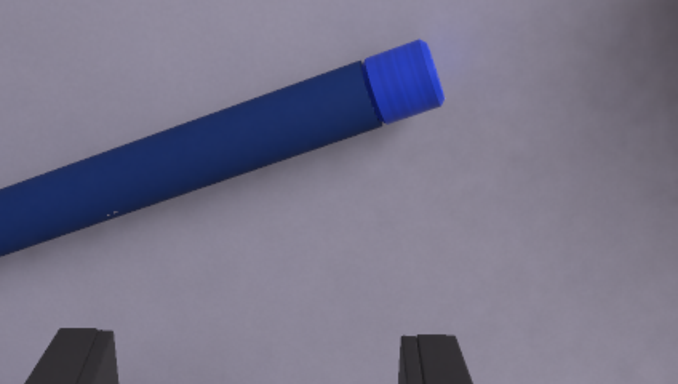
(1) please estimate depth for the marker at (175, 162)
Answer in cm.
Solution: Roughly 16.5 cm
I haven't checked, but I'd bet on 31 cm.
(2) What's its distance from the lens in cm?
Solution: Roughly 16.5 cm
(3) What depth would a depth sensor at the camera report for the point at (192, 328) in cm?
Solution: Roughly 19.3 cm
